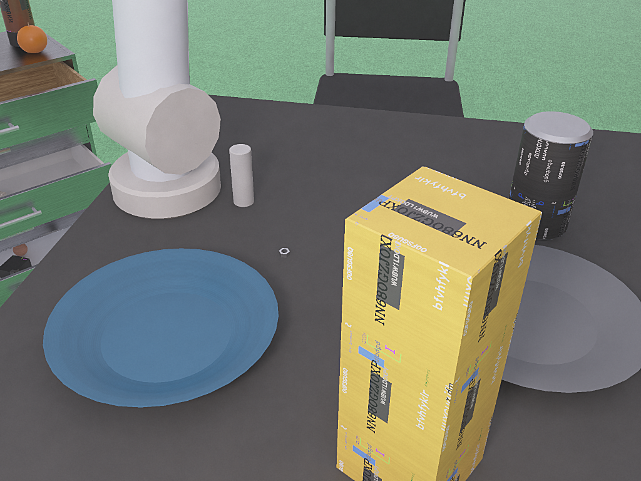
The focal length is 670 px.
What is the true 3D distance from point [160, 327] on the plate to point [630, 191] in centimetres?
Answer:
56.5
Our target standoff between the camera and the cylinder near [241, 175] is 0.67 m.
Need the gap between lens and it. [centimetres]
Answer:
73.1
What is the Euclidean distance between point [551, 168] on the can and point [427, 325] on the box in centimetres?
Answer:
36.9
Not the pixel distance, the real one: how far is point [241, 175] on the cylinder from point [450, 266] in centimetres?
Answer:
44.6
